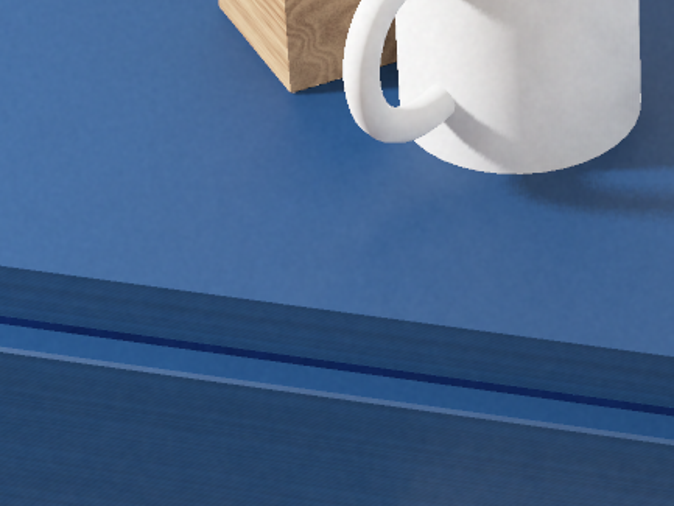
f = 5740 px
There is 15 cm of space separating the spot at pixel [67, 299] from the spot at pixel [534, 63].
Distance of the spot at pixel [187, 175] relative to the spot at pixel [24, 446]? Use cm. About 9 cm.
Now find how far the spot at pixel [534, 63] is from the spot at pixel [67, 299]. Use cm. 15 cm.
